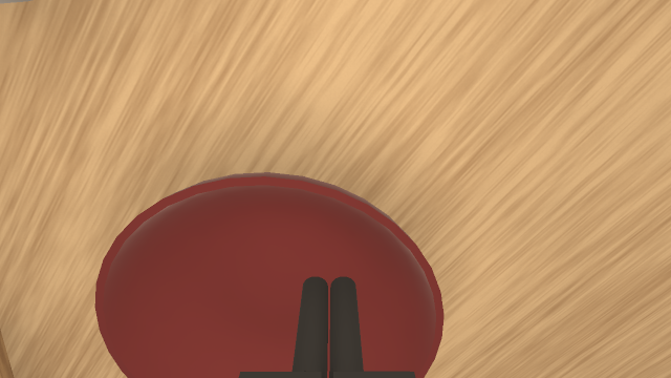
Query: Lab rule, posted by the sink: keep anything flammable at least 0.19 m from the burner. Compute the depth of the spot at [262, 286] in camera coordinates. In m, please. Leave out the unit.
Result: 0.175
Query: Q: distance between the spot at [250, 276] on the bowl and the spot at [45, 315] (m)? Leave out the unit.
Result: 0.112
